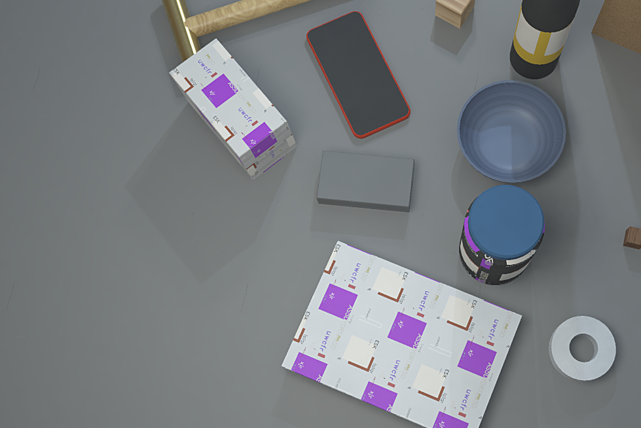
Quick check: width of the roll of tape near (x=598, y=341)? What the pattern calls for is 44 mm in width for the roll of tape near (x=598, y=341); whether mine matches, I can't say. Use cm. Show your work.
Depth ≈ 89.7 cm
Edges: (552, 361), (612, 335)
Span in pixels = sqrt((612 - 552)^2 + (361 - 335)^2) = 65 px
Focal length ≈ 810 px
Actual span = depth * span in pixels / focal length = 89.7 * 65 / 810 = 7.2 cm
